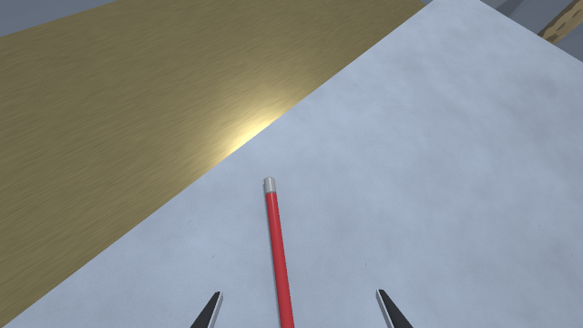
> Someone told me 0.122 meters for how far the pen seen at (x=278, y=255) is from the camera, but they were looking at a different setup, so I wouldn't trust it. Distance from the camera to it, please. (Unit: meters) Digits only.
0.167
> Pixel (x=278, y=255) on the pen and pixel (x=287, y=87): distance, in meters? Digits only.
0.144
